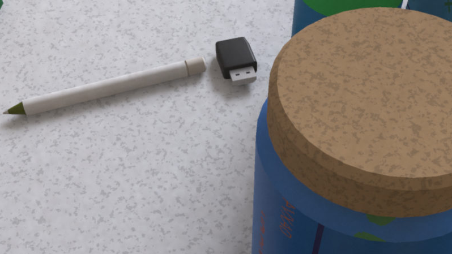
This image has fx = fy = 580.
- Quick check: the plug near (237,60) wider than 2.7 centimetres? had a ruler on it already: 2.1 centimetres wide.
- No.
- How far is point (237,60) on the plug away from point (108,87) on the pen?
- Approximately 7.4 centimetres.
